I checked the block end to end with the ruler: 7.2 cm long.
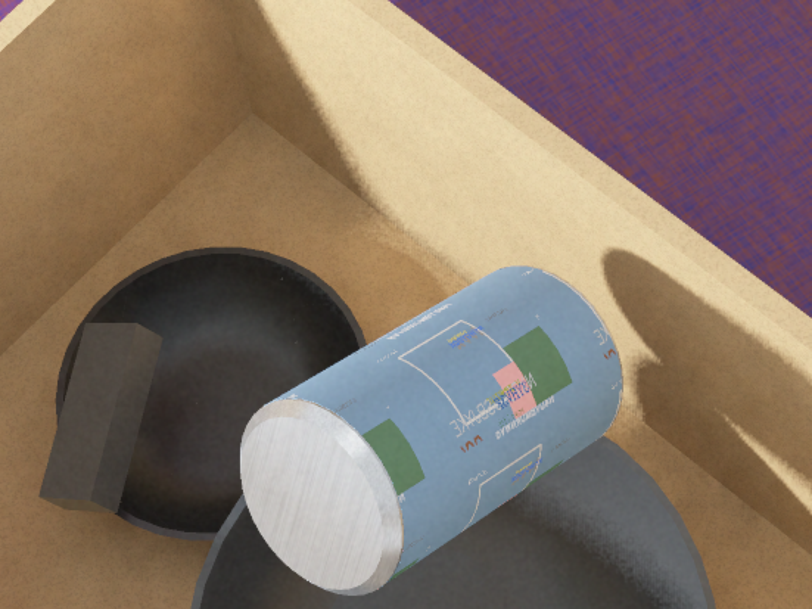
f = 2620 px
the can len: 13.3 cm
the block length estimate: 7.2 cm
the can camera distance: 79.7 cm
